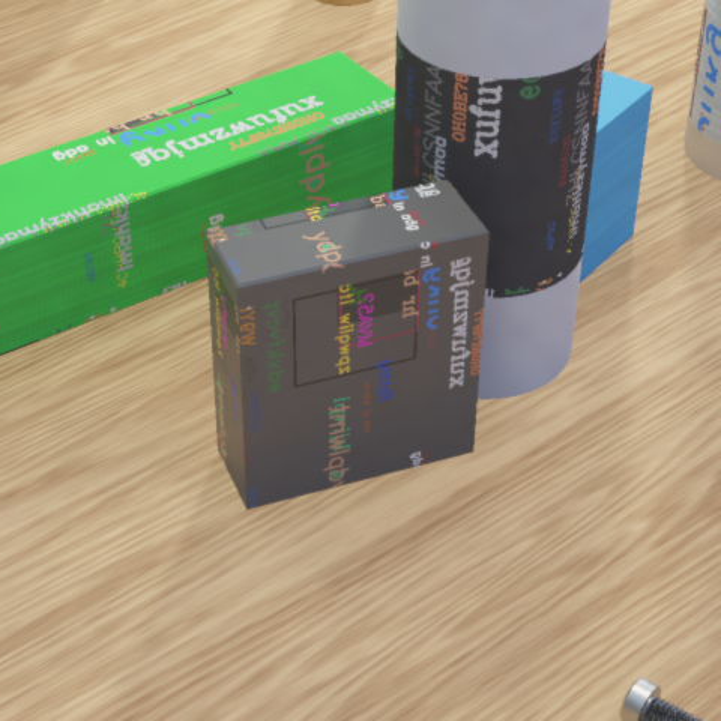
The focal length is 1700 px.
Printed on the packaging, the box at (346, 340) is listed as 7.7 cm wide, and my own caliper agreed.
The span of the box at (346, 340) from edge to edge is 7.7 cm.
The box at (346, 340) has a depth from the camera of 46.2 cm.
